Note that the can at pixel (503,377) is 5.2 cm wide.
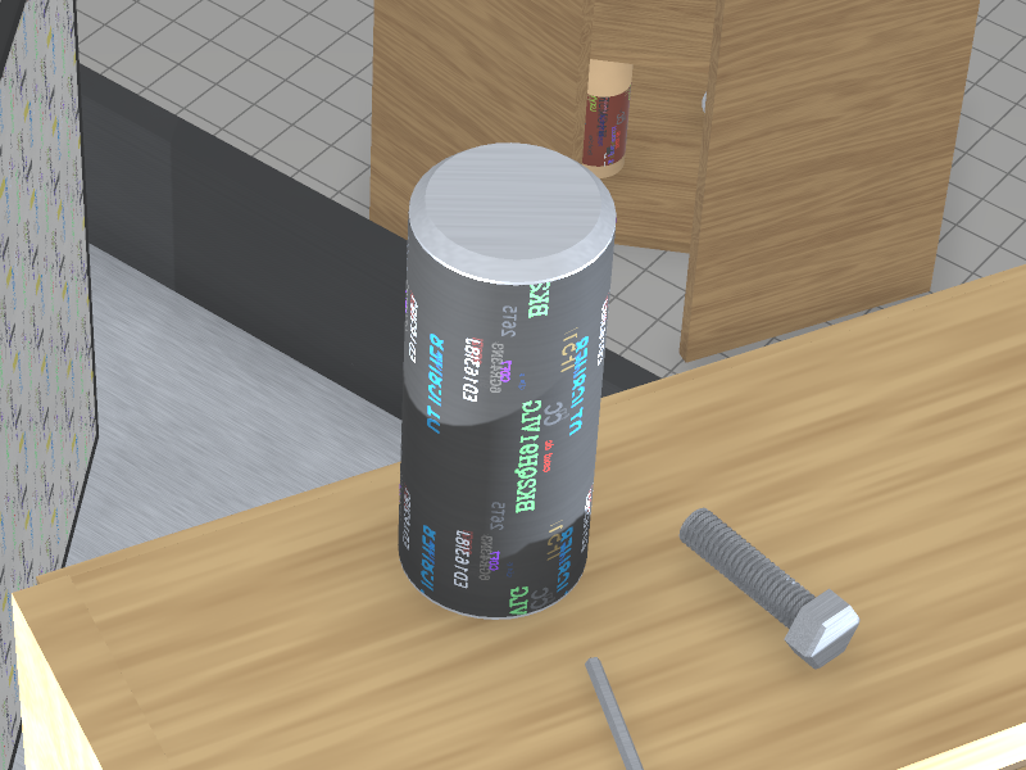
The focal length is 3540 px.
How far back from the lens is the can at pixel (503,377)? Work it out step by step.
Real size = 5.2 cm (your figure)
Edges: (403, 373), (600, 388)
Size in the image = √((600 − 403)² + (388 − 373)²) = 198 px
Depth = focal length × real size / size in the image = 3540 × 5.2 / 198 = 93.0 cm
